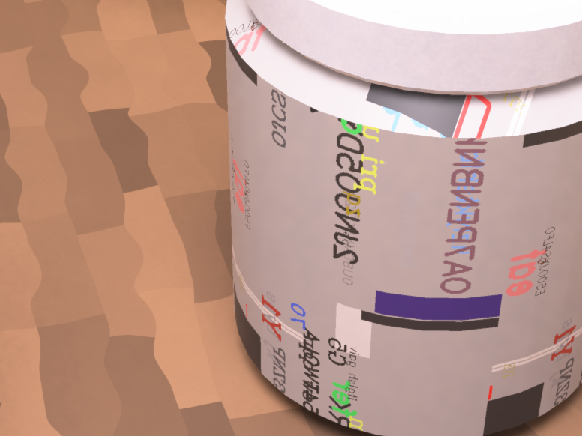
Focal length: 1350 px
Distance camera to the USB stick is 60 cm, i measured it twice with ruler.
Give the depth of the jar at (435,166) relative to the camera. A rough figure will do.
23 cm
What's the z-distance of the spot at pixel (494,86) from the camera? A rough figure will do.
22 cm
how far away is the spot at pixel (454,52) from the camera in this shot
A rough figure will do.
22 cm
